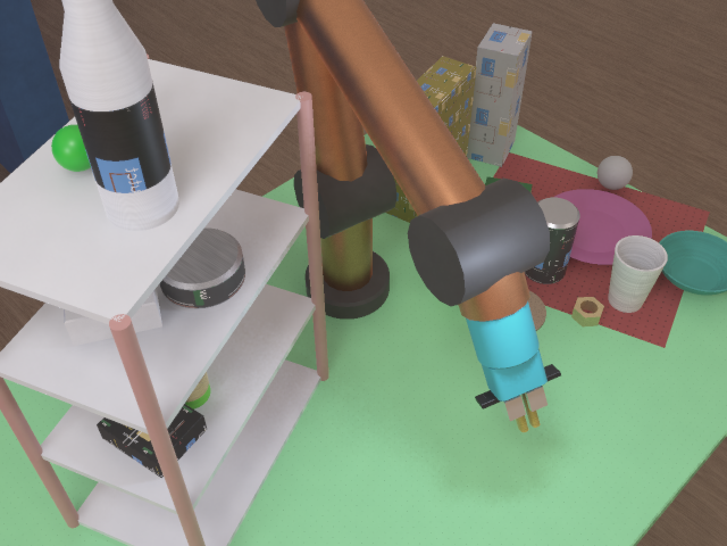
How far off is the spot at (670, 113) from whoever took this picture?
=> About 3.063 meters.
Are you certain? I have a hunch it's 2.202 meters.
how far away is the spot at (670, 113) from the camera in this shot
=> About 3.063 meters.
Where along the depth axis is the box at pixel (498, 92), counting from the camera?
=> About 1.311 meters.
